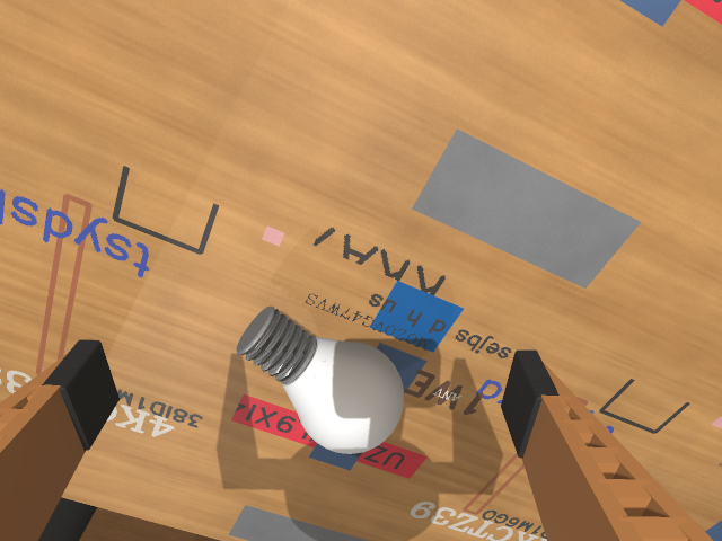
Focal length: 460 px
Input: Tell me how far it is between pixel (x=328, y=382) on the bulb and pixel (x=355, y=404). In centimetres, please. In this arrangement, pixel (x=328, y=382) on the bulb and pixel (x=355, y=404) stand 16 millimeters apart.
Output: 1.6 cm
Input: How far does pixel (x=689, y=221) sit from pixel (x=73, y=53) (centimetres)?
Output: around 28.6 cm
